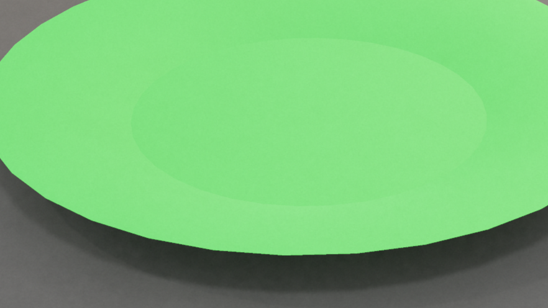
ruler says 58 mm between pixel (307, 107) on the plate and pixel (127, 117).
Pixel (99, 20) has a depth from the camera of 420 mm.
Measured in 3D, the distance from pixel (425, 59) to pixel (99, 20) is 116 mm.
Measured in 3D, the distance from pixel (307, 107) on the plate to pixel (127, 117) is 58 mm.
